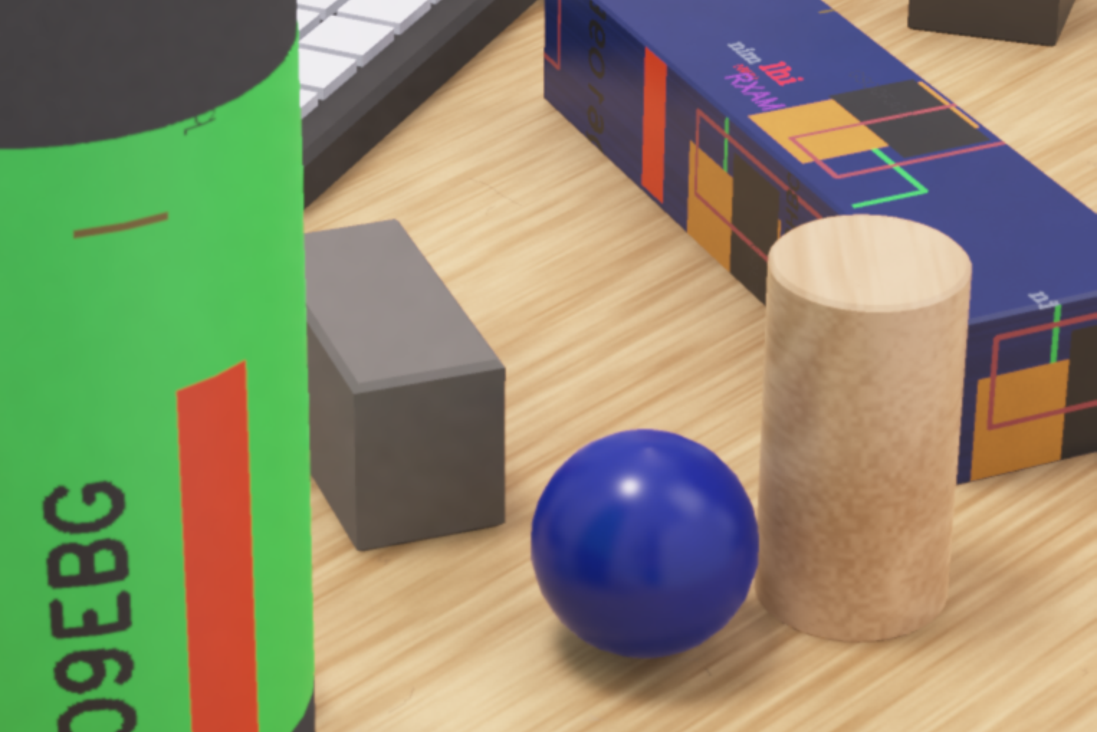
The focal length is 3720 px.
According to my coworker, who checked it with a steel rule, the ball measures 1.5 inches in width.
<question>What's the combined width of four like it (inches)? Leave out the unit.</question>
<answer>6</answer>
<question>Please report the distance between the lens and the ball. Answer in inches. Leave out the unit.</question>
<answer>24.2</answer>
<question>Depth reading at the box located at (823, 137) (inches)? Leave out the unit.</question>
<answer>28.9</answer>
